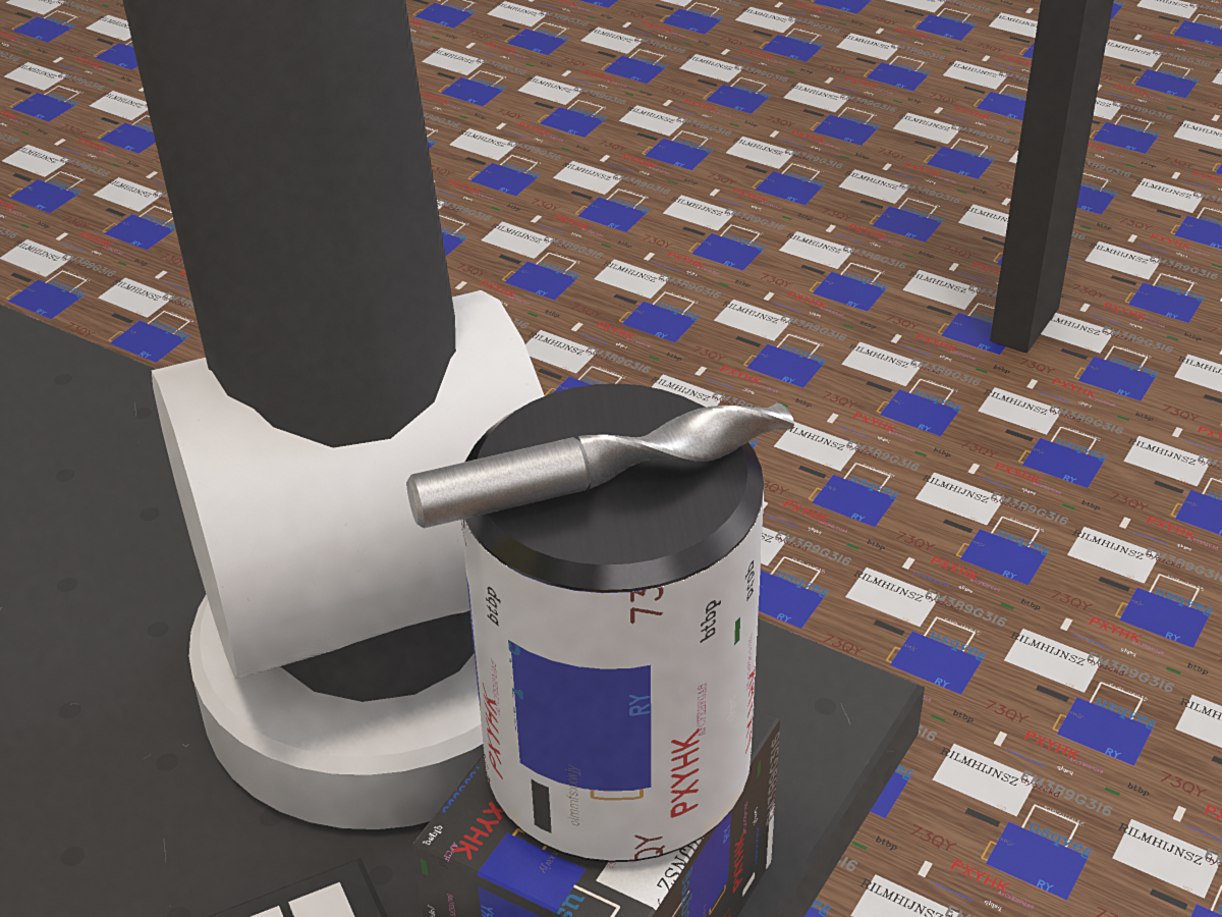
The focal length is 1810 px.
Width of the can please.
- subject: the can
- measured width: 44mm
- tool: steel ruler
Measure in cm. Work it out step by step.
Actual span ≈ 4.4 cm (as stated)
Answer: 4.4 cm
